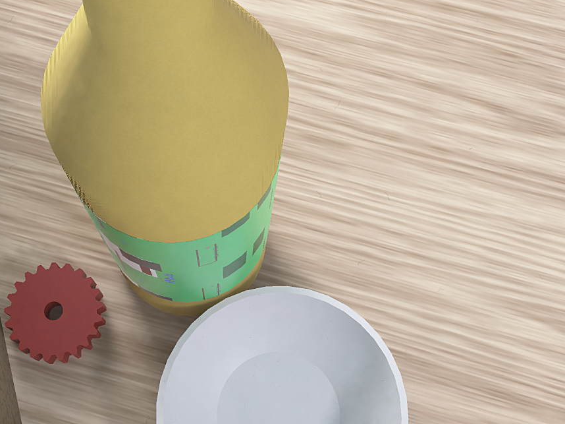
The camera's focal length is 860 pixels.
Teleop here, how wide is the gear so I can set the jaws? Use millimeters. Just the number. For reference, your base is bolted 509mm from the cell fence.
46

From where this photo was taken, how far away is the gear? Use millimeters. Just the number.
416

